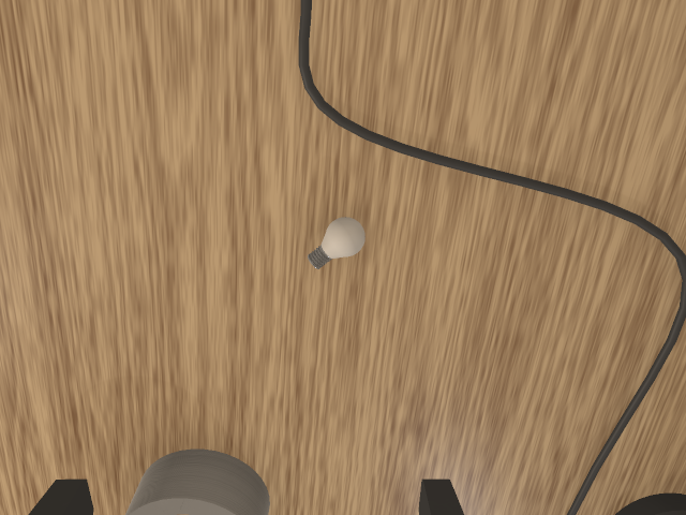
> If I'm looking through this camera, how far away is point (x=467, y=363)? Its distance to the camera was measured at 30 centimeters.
30 centimeters
